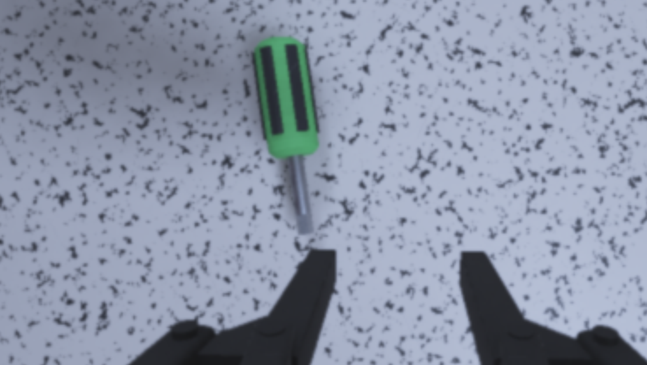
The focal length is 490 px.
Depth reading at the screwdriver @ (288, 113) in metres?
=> 0.236 m.
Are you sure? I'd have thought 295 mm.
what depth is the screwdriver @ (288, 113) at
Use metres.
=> 0.236 m.
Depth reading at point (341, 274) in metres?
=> 0.257 m.
